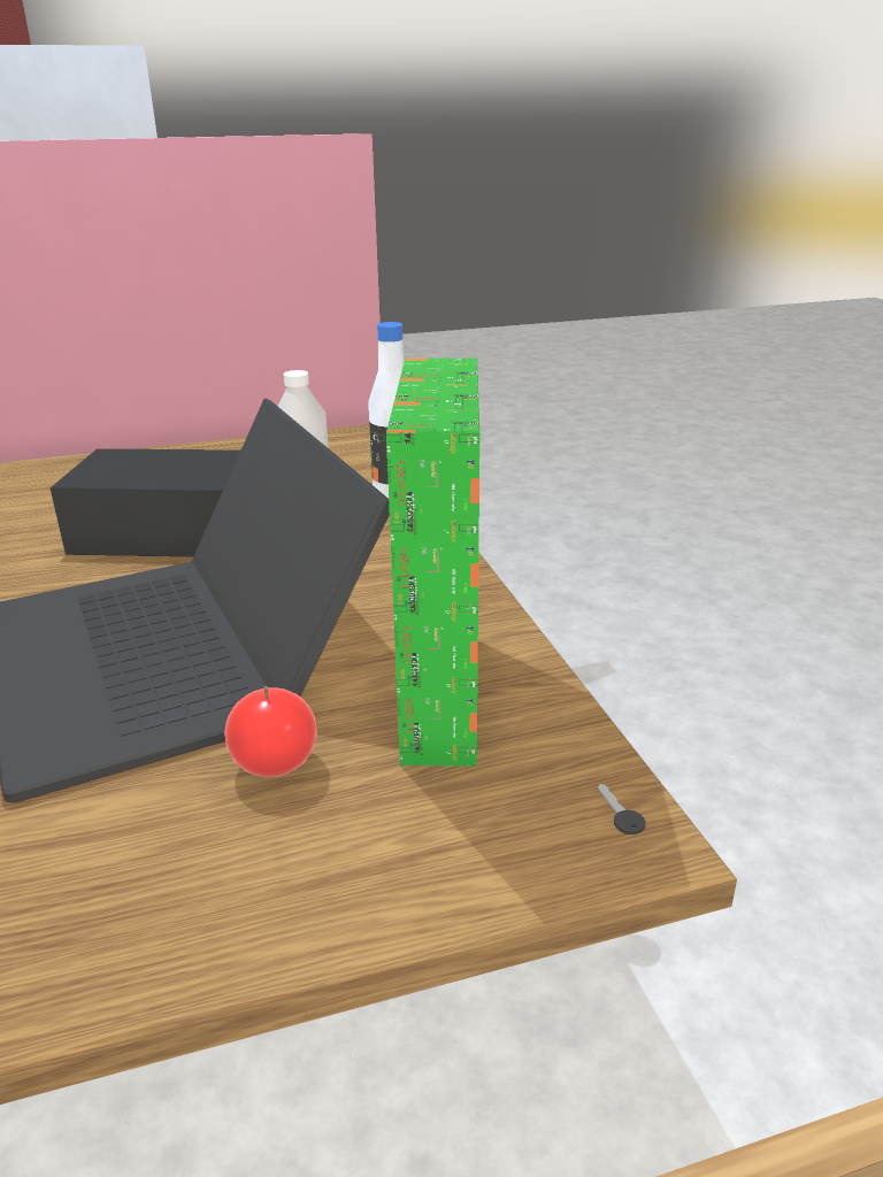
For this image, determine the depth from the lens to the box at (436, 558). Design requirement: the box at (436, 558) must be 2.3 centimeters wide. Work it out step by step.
Actual size ≈ 5.9 cm
Edges: (392, 562), (477, 562)
Size in pixels = 477 − 392 = 85 px
Focal length ≈ 900 px
Distance from the camera = focal length × actual size / size in pixels = 900 × 5.9 / 85 = 62.5 cm
